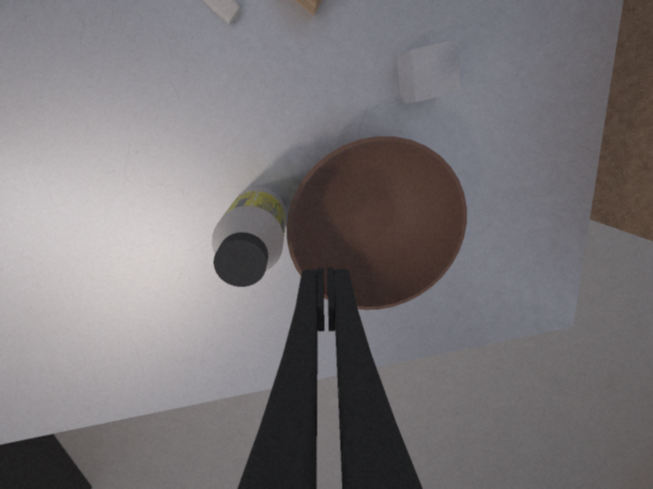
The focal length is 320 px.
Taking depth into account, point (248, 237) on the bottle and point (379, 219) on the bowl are 140 millimetres apart.
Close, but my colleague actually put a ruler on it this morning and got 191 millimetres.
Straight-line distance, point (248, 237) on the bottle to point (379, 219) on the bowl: 191 millimetres.
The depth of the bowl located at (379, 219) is 390 millimetres.
